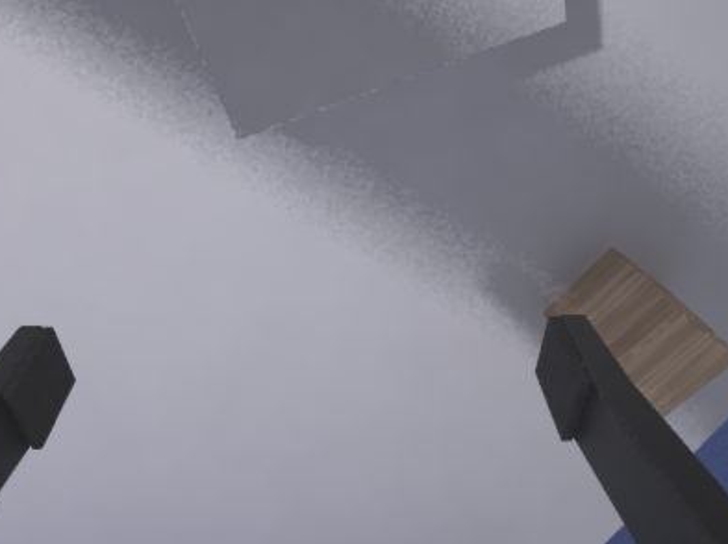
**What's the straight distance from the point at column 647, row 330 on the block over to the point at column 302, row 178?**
approx. 0.195 m

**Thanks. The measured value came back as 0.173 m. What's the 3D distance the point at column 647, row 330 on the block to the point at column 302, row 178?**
0.173 m

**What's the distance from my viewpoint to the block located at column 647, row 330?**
approx. 0.27 m

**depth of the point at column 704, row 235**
approx. 0.318 m

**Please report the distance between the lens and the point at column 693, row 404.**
approx. 0.389 m

